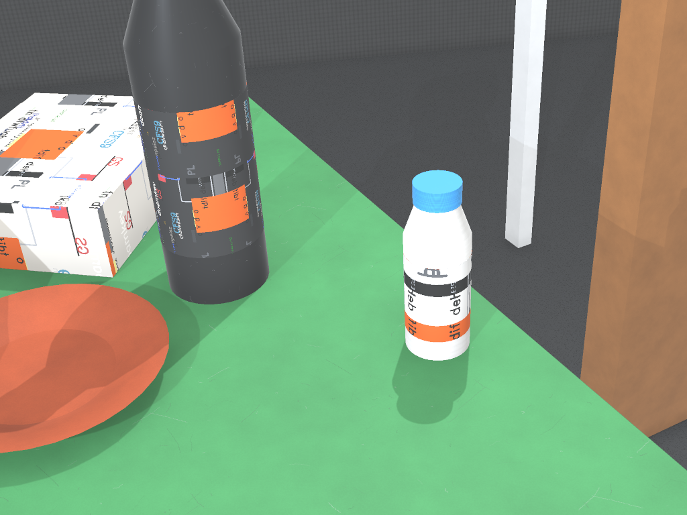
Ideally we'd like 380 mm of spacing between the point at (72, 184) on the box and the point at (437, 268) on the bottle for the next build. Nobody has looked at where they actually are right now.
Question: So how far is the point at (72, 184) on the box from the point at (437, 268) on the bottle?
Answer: 309 mm

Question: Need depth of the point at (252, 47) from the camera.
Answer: 3507 mm

